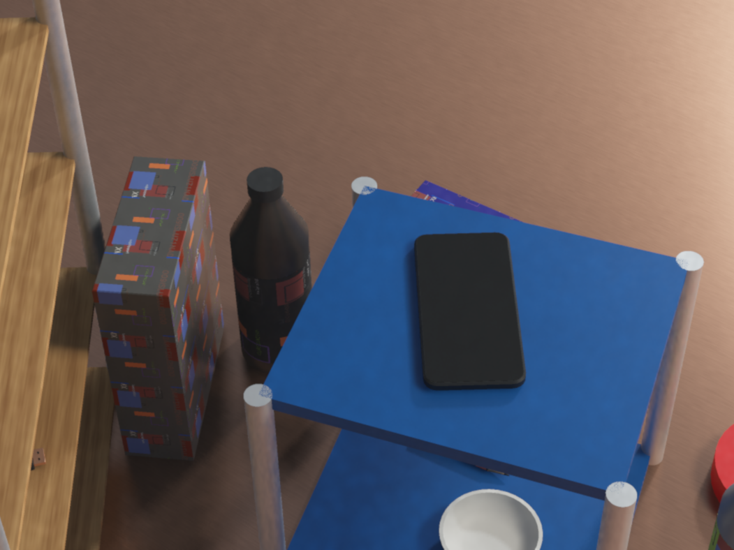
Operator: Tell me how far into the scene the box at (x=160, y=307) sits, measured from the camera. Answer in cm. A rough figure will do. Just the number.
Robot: 122
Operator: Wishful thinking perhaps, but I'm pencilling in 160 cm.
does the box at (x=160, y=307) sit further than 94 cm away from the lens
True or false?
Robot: True.
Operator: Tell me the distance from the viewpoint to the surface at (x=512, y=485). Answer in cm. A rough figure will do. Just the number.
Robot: 133
